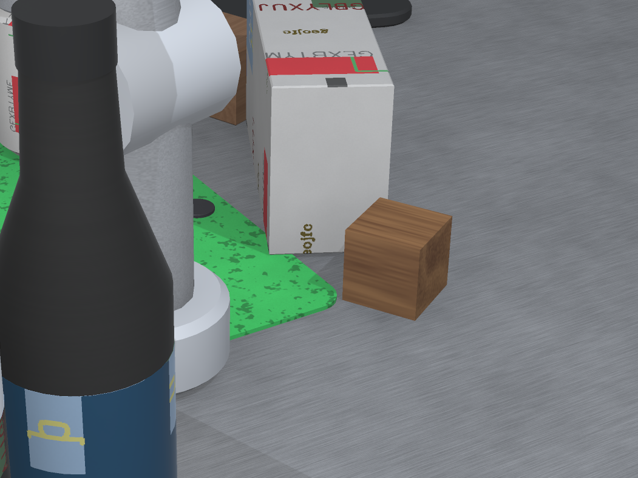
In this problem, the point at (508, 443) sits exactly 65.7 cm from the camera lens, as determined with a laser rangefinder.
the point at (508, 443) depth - 65.7 cm
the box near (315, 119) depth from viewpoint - 75.3 cm
